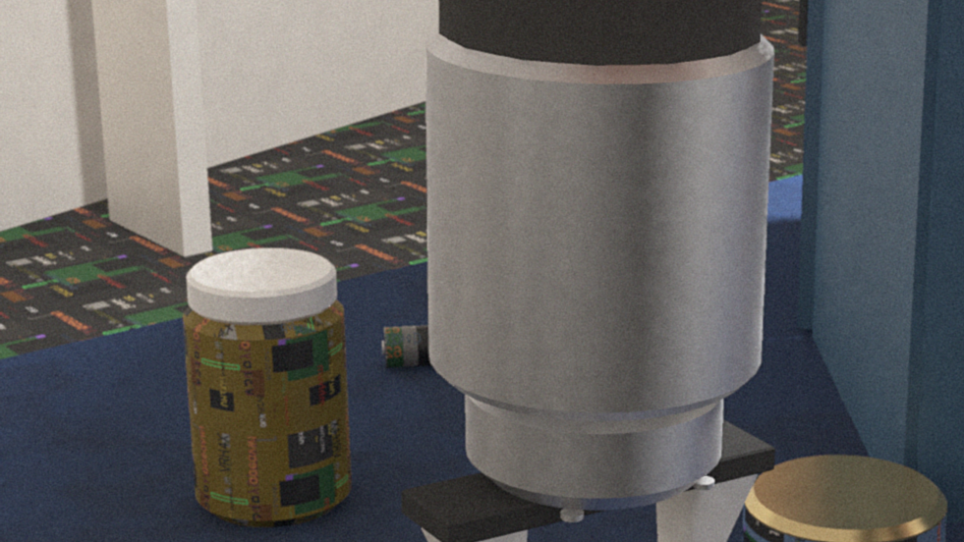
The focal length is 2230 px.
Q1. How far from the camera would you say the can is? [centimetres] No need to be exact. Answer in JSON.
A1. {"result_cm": 90}

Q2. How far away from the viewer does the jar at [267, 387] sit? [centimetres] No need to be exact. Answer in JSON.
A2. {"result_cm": 94}

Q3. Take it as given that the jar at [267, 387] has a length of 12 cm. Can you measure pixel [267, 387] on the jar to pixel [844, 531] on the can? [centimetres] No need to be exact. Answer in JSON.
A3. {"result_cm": 25}

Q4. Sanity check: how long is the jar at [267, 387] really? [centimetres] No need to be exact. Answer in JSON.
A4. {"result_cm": 12}

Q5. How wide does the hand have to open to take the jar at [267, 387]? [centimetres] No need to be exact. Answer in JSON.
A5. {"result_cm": 7}

